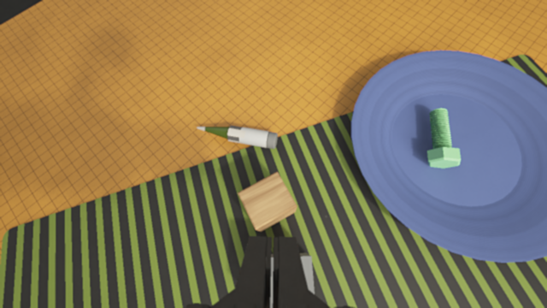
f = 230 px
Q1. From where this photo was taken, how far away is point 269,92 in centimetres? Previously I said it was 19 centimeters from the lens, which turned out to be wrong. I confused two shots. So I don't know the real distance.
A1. Approximately 28.5 centimeters.

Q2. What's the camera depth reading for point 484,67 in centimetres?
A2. Approximately 25.8 centimeters.

